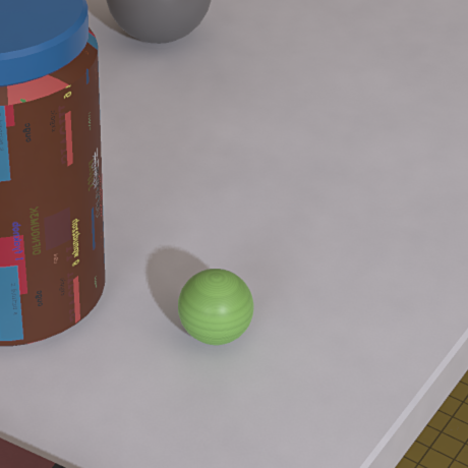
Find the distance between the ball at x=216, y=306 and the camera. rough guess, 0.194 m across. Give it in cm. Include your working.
Actual span ≈ 3.3 cm
Edge pixels: (178, 306), (253, 306)
Span in the image = 253 - 178 = 75 px
Focal length ≈ 1250 px
Distance from the camera = focal length * actual span / span in the image = 1250 * 3.3 / 75 = 55.0 cm
